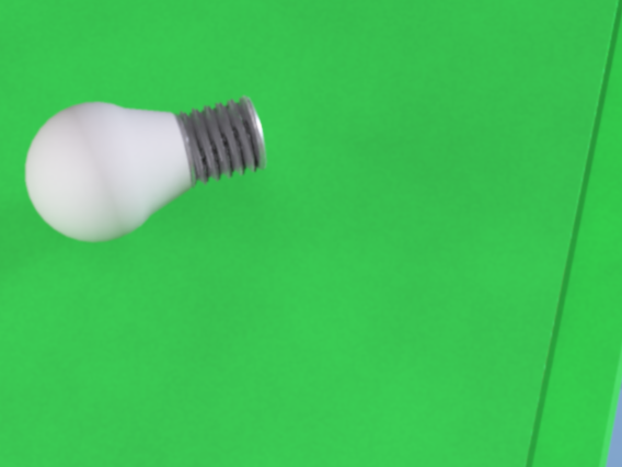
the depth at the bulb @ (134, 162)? around 52.2 centimeters
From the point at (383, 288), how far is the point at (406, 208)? around 1.4 centimeters
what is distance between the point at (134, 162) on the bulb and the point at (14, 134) around 3.1 centimeters
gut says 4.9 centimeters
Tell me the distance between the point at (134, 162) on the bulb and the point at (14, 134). around 3.1 centimeters
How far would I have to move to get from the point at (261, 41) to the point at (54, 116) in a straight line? around 4.3 centimeters
